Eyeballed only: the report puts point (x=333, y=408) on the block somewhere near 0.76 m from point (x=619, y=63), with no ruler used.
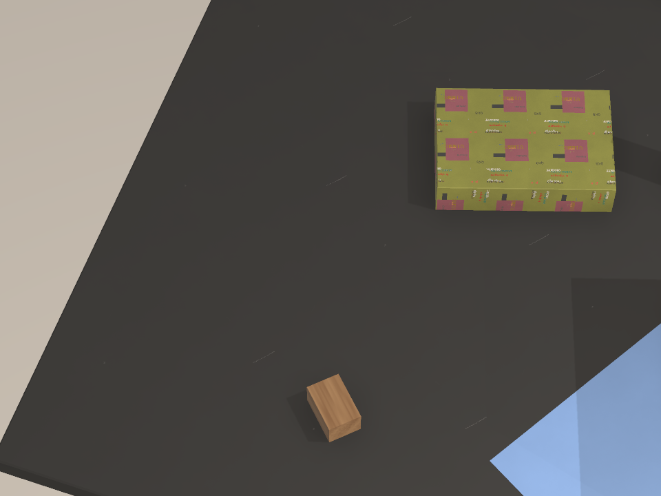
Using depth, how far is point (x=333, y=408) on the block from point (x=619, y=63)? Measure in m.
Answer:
0.59
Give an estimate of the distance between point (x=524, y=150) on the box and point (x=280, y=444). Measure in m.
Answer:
0.44
